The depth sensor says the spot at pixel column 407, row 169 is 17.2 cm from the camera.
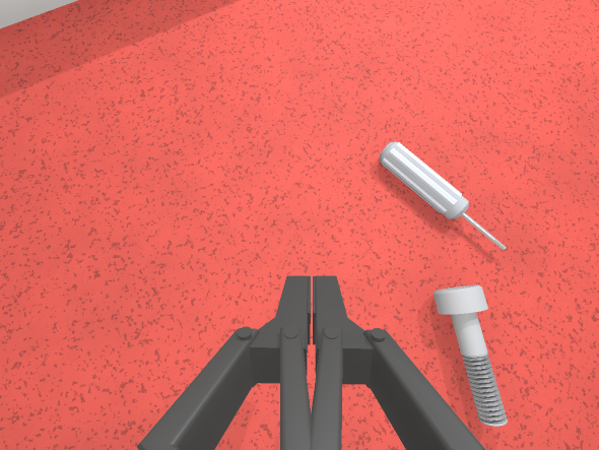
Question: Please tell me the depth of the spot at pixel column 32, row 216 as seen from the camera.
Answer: ~17.6 cm

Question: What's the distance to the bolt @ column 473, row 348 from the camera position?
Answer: ~14.2 cm

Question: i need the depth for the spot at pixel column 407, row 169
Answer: 17.2 cm

